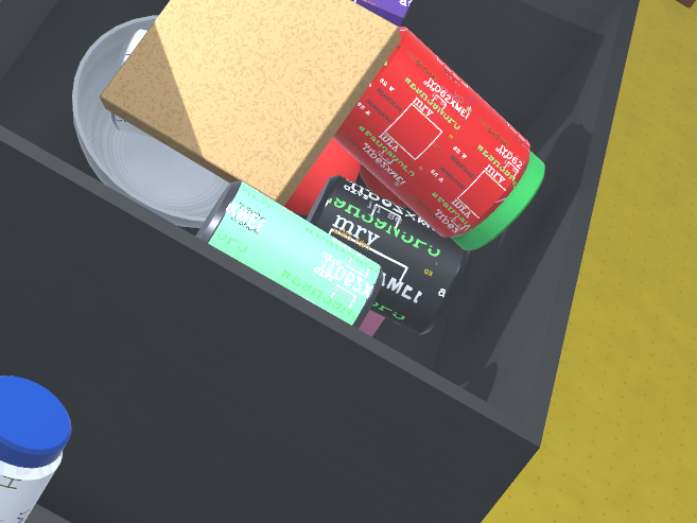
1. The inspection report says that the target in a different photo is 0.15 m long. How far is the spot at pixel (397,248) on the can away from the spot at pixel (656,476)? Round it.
About 1.9 m.
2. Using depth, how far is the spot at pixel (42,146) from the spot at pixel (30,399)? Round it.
About 0.4 m.
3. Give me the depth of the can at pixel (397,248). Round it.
About 1.5 m.
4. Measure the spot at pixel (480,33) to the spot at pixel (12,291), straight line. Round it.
About 0.6 m.
